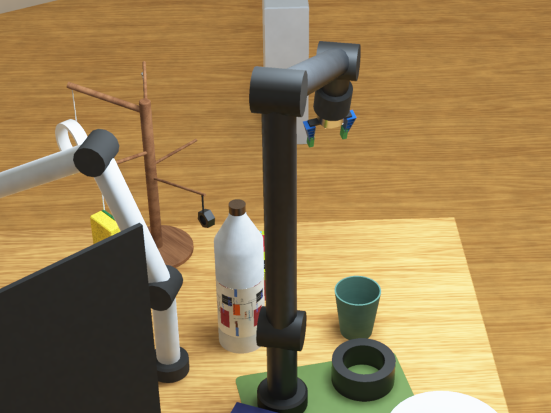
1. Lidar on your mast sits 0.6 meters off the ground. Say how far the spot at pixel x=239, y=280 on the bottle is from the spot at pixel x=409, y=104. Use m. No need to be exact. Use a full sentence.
In the real scene, the spot at pixel x=239, y=280 on the bottle and the spot at pixel x=409, y=104 are separated by 2.3 meters, point to point.
